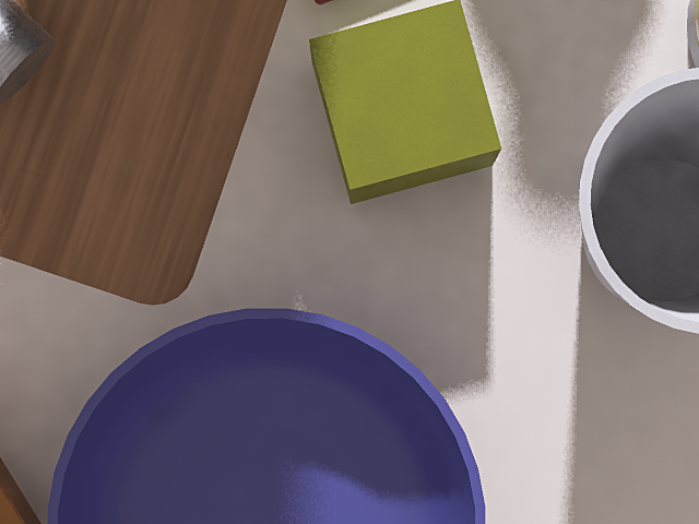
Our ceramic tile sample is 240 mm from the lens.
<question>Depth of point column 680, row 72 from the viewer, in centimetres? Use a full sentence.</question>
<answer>Point column 680, row 72 is at a depth of 60.5cm.</answer>
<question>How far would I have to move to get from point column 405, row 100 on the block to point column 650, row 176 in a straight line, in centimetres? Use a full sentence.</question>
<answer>Measured point to point, point column 405, row 100 on the block and point column 650, row 176 are 8.7cm apart.</answer>
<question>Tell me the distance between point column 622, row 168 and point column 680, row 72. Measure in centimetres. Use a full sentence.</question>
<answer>The straight-line distance between point column 622, row 168 and point column 680, row 72 is 8.9cm.</answer>
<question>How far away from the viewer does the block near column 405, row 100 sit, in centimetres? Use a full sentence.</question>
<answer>Measured from the camera, the block near column 405, row 100 is 66cm away.</answer>
